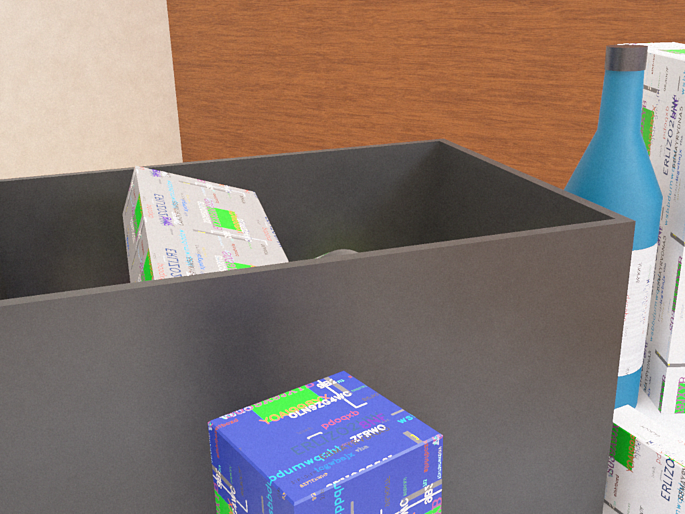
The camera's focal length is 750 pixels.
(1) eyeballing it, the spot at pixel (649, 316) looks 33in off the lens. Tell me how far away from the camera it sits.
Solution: Close to 25.9in.
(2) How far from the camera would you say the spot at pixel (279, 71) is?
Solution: Its depth is about 162.8in.
